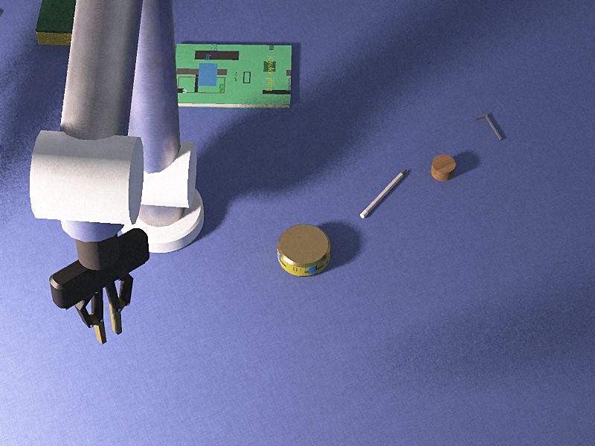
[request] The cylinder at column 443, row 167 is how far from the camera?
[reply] about 2.31 metres
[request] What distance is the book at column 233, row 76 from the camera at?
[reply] about 2.44 metres
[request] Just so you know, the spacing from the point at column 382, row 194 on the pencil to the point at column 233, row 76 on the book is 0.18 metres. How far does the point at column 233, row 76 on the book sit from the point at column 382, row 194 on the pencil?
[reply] 0.18 metres
